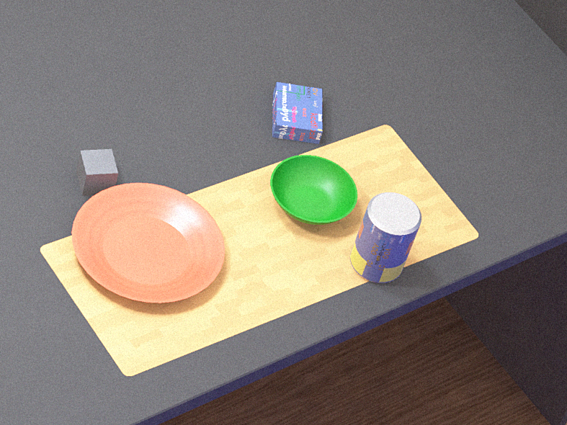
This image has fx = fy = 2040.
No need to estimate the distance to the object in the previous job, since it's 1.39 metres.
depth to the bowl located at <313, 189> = 2.83 metres
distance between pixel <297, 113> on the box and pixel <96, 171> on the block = 0.33 metres
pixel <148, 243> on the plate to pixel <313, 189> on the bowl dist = 0.26 metres
